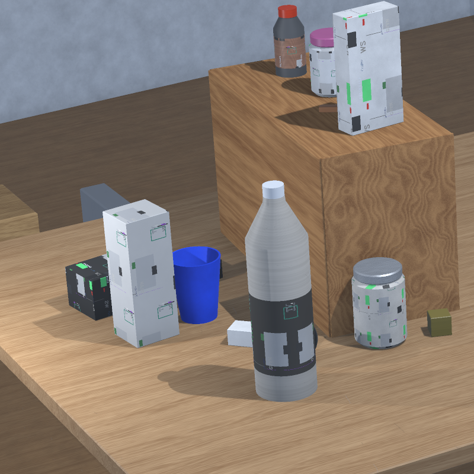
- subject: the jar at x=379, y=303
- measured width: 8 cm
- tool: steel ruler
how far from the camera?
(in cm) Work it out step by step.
Real size ~ 8.0 cm (from the question)
Edges: (353, 304), (405, 301)
Size in the image = sqrt((405 - 353)**2 + (304 - 301)**2) = 52 px
Focal length ~ 2260 px
Depth = focal length * real size / size in the image = 2260 * 8.0 / 52 = 347.7 cm
